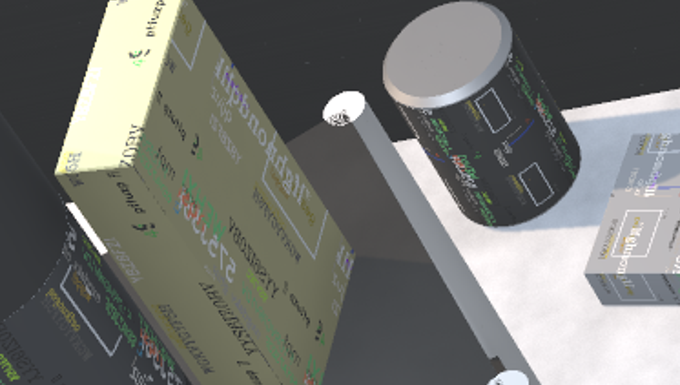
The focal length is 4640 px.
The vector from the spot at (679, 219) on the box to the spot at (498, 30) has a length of 0.14 metres.
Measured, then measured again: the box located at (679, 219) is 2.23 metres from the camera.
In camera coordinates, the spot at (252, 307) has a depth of 1.78 metres.
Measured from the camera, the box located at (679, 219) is 2.23 metres away.
